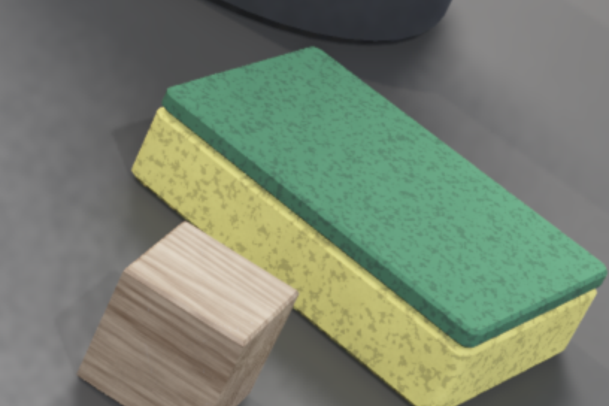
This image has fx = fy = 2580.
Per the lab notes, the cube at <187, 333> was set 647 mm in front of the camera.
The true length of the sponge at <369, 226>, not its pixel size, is 132 mm.
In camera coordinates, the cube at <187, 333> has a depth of 647 mm.
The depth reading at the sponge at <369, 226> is 721 mm.
